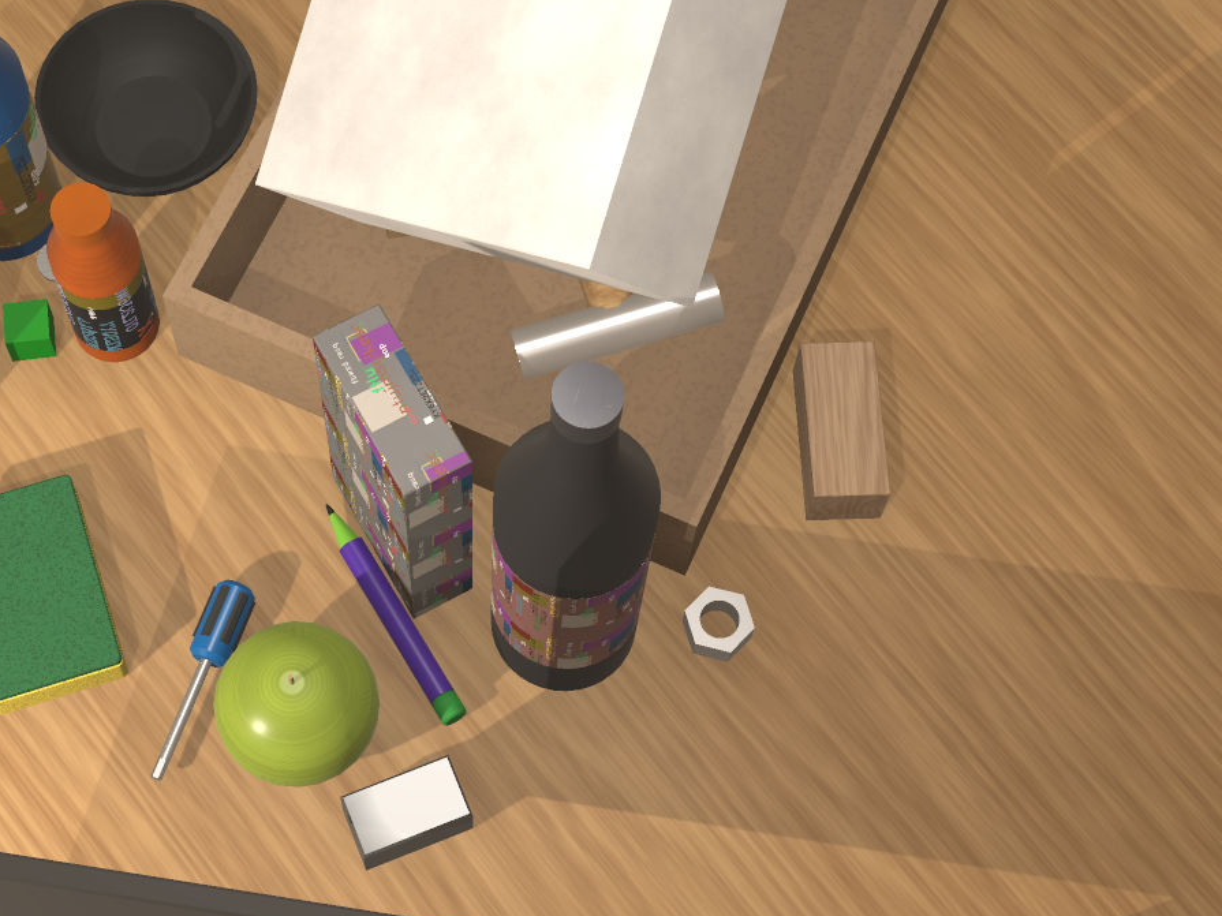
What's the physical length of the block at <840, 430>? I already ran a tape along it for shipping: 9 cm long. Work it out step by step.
True size = 9.0 cm (your figure)
So the length is 9.0 cm.
